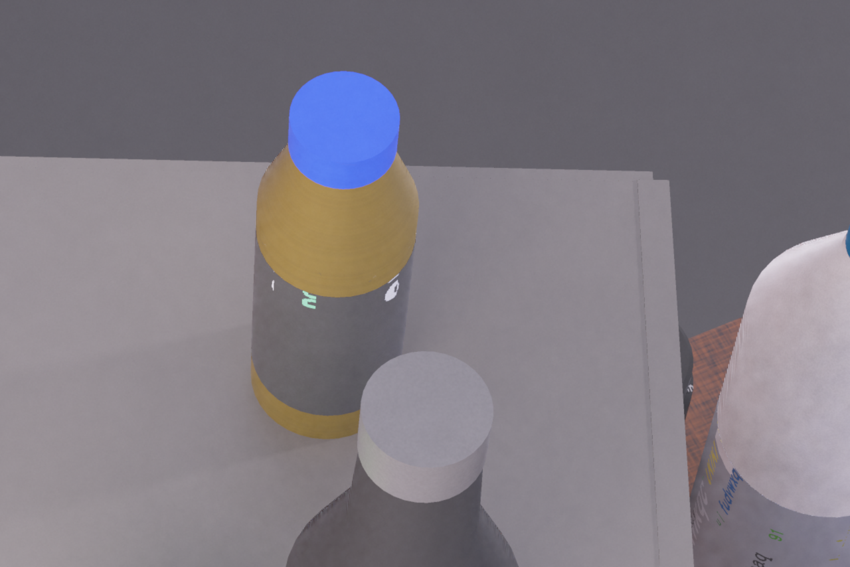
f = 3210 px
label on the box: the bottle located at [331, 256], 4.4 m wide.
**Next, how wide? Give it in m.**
About 0.045 m, going by the photo. Is 4.4 m a typo?

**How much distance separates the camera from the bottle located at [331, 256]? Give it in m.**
0.892 m.

